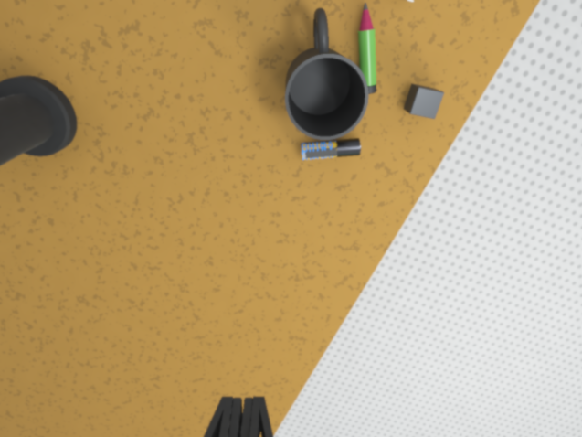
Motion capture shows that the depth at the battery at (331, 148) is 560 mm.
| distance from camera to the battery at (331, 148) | 560 mm |
